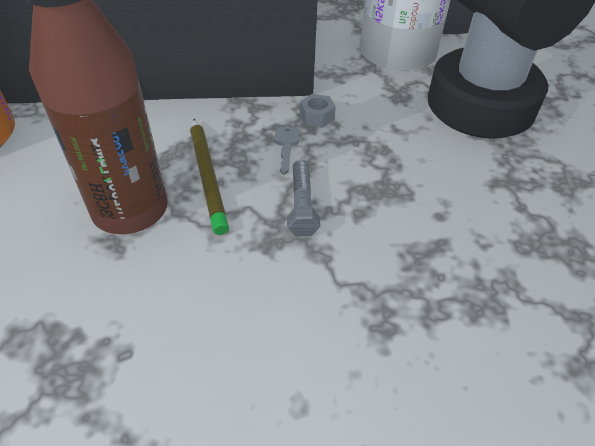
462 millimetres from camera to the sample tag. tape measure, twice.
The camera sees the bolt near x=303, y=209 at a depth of 324 millimetres.
